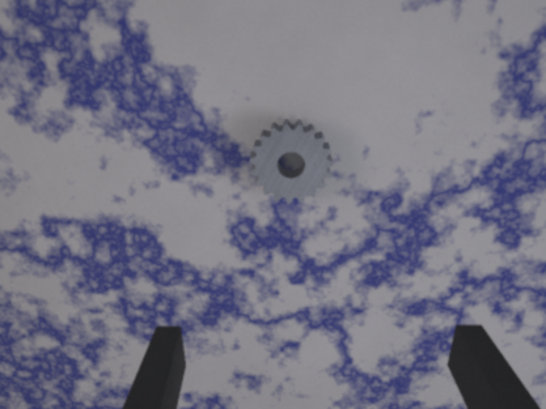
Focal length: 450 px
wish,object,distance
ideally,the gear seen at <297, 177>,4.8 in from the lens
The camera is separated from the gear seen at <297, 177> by 8.2 in.
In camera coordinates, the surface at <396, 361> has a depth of 10.5 in.
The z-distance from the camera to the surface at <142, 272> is 9.7 in.
